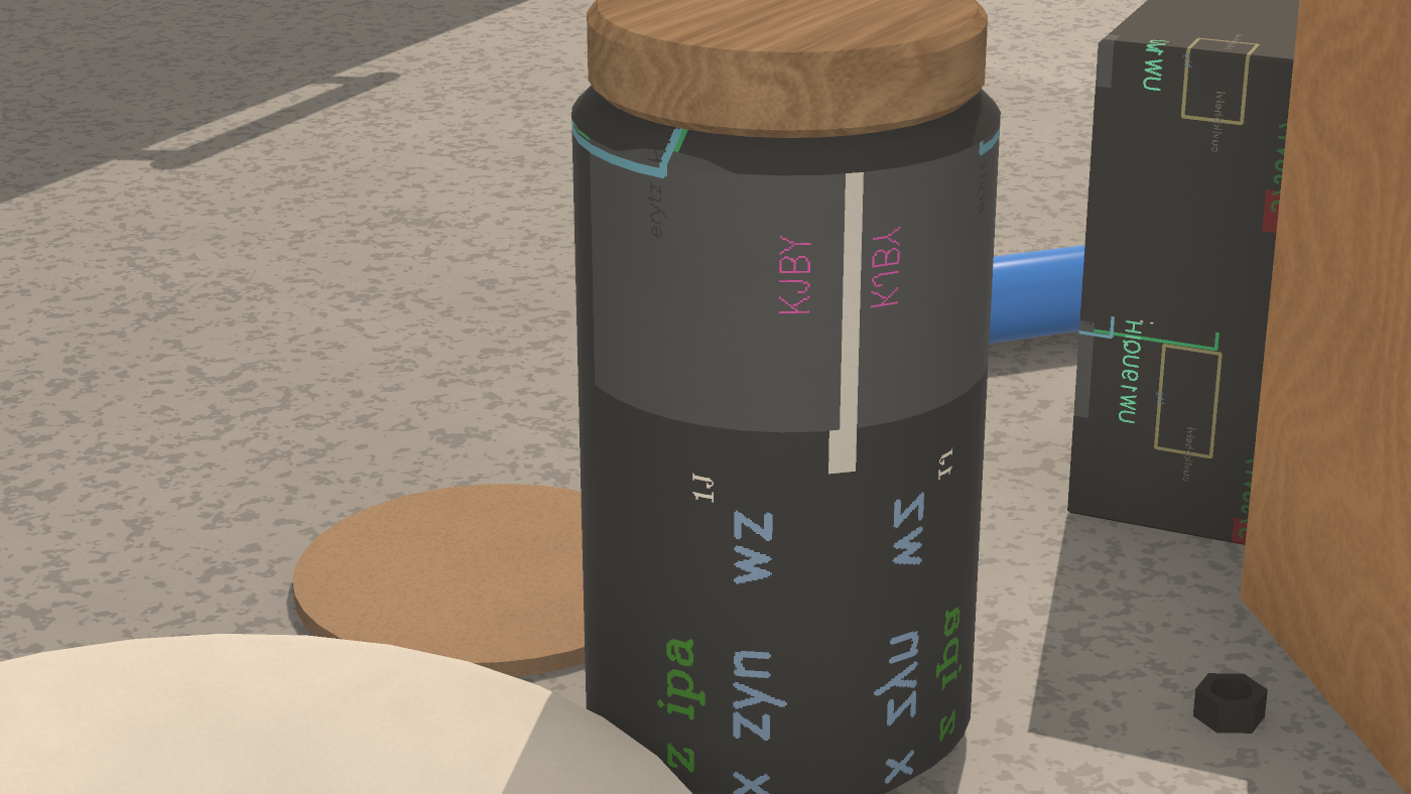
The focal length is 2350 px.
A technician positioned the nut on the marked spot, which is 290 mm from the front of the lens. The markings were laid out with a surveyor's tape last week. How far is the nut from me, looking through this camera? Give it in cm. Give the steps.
Distance ≈ 29.0 cm (given)
So the depth is 29.0 cm.
